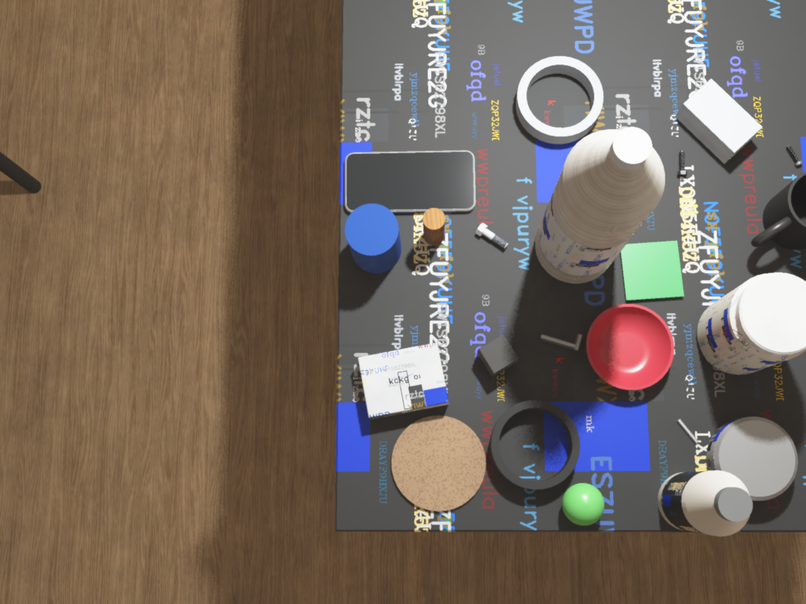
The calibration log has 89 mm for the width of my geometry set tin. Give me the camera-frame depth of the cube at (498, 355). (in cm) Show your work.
Actual size ~ 3.3 cm
Edge pixels: (484, 363), (511, 347)
Size in pixels = sqrt((511 - 484)**2 + (363 - 347)**2) = 31 px
Focal length ~ 940 px
Depth = focal length * actual size / size in pixels = 940 * 3.3 / 31 = 100.1 cm
